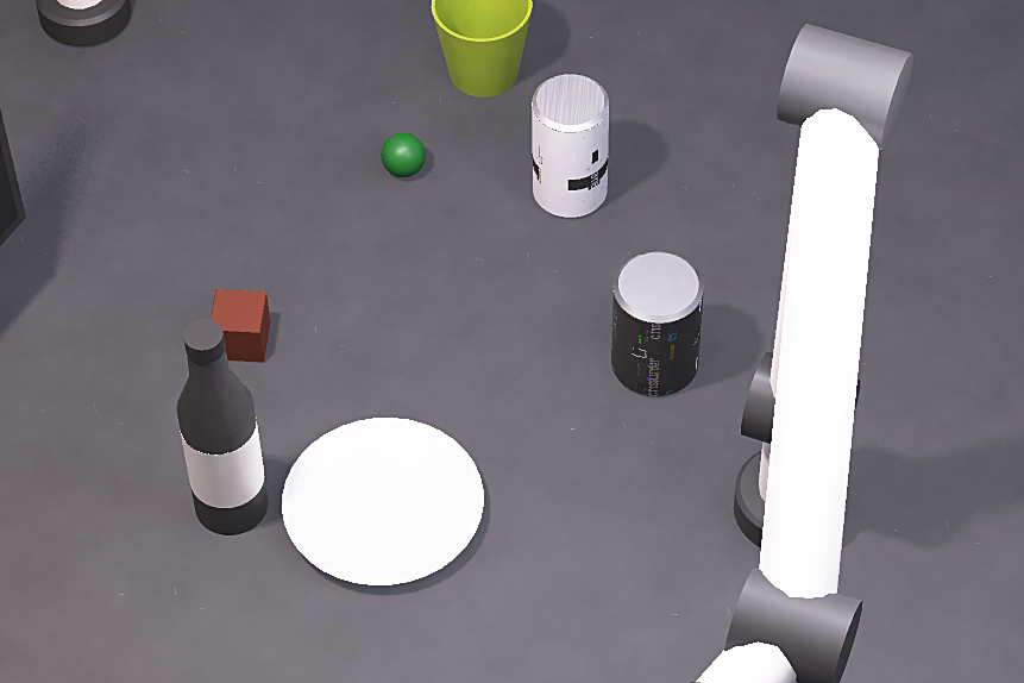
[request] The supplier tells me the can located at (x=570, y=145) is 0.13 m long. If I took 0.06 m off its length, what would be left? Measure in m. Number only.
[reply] 0.07
